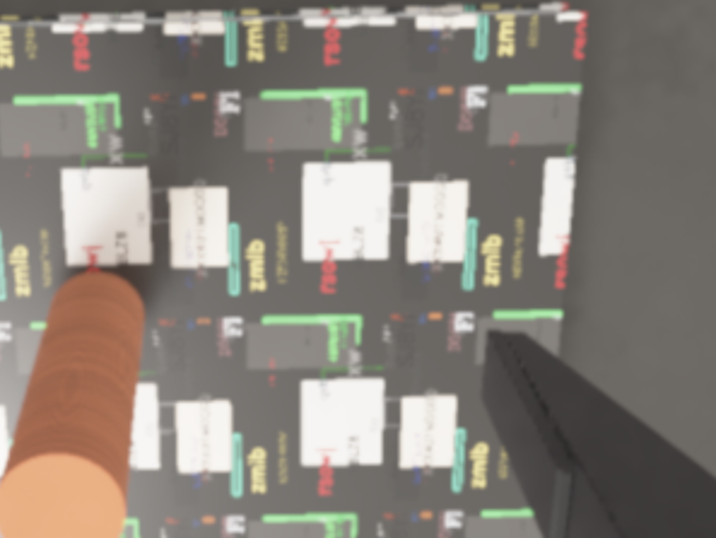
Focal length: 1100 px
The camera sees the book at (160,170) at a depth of 261 millimeters.
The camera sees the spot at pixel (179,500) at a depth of 298 millimeters.
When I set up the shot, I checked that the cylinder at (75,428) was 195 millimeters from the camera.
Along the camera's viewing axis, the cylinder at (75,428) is 195 millimeters out.
